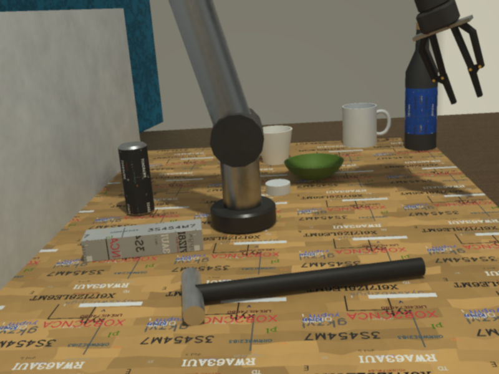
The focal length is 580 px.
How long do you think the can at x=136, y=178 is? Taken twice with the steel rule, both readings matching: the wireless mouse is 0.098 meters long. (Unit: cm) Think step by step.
Depth ~ 107.6 cm
Endpoints: (131, 141), (140, 215)
Span in pixels = sqrt((140 - 131)**2 + (215 - 141)**2) = 75 px
Physical span = depth * span in pixels / focal length = 107.6 * 75 / 580 = 13.9 cm
